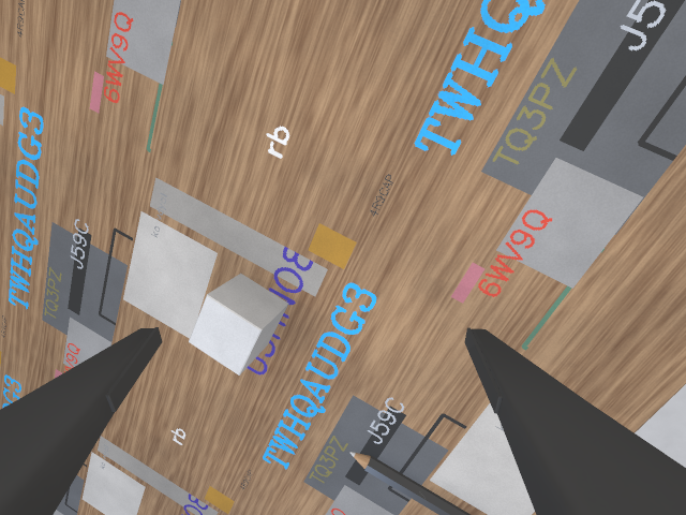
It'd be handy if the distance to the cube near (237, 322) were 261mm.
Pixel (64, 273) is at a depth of 247mm.
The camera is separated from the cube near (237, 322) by 178mm.
